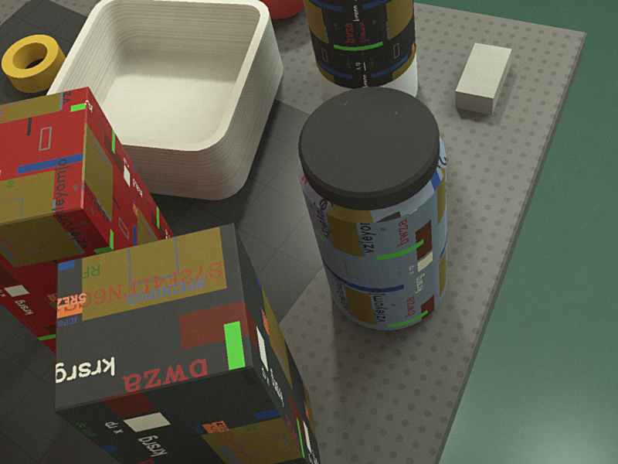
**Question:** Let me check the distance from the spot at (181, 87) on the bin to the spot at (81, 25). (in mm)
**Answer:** Approx. 142 mm.

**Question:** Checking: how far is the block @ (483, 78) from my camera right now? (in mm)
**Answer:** Approx. 572 mm.

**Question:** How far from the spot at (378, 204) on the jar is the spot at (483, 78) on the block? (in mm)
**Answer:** Approx. 242 mm.

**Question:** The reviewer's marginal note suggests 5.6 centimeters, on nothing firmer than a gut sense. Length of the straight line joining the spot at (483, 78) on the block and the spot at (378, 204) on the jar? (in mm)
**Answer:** Approx. 242 mm.

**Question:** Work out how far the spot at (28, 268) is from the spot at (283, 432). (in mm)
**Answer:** Approx. 143 mm.

